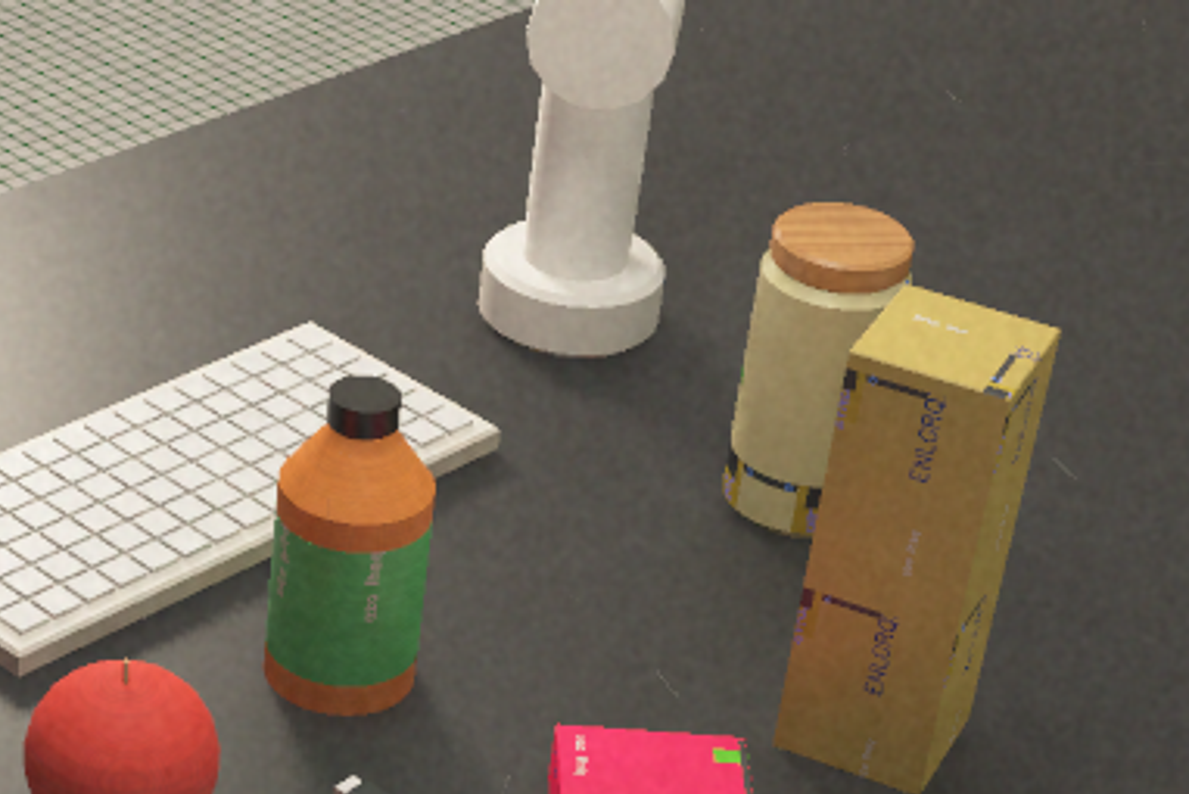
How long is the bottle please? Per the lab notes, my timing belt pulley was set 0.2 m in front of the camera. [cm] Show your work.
Distance ≈ 136.7 cm
Edges: (337, 715), (365, 373)
Apparent size = √((365 - 337)² + (715 - 373)²) = 343 px
Focal length ≈ 3290 px
Real size = distance × apparent size / focal length = 136.7 × 343 / 3290 = 14.3 cm
